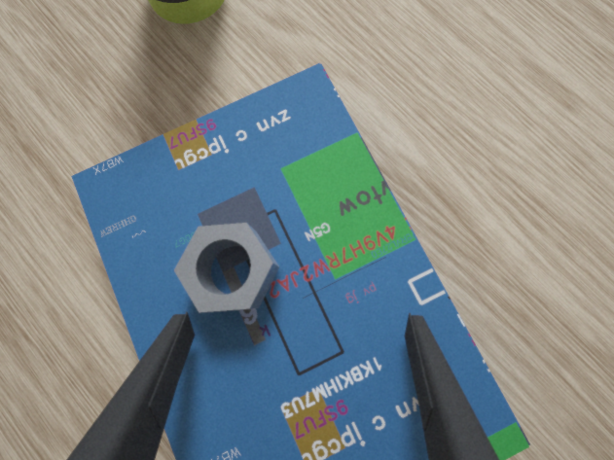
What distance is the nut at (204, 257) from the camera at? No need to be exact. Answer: It's roughly 15 cm from the lens.
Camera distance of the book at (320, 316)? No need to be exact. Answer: About 15 cm.
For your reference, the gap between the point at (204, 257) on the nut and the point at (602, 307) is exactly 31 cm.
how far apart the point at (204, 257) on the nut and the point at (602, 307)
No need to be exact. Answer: It comes to 31 cm.
